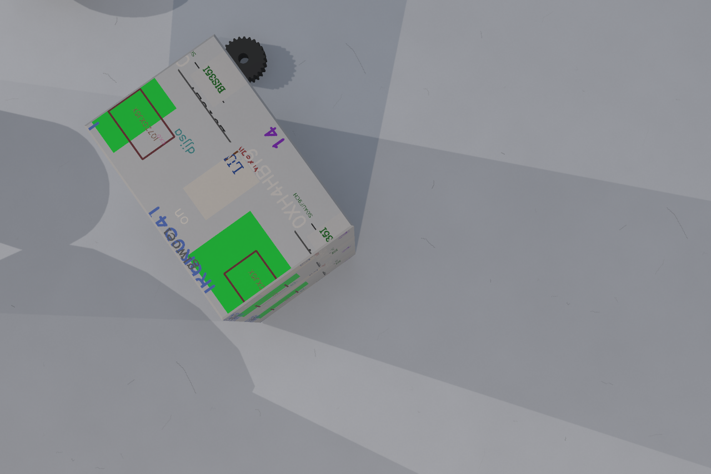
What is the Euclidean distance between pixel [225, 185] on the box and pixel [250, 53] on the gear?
Approx. 17.4 centimeters

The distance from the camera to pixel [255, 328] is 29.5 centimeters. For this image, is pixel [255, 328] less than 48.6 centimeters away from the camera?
Yes

